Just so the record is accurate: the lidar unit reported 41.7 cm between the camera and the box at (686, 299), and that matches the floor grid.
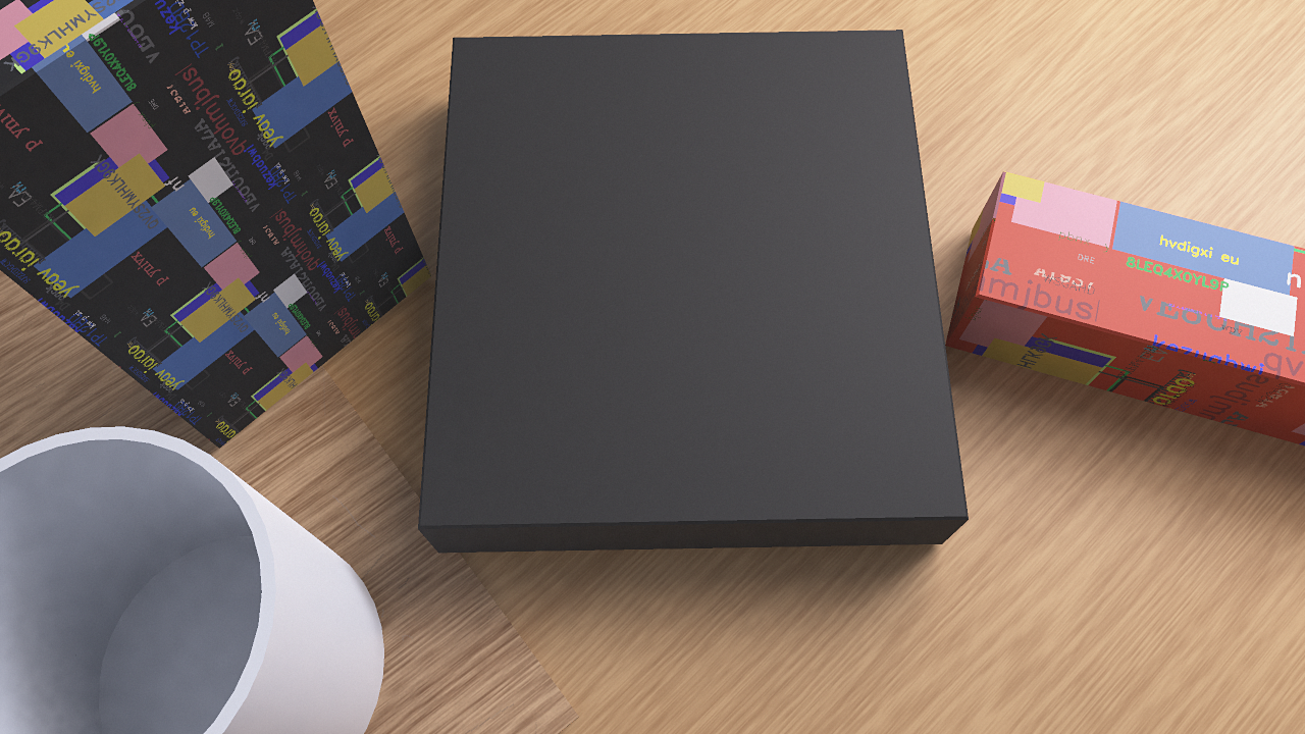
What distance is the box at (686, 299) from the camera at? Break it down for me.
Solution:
Distance = 41.7 cm (your figure)
Answer: 41.7 cm
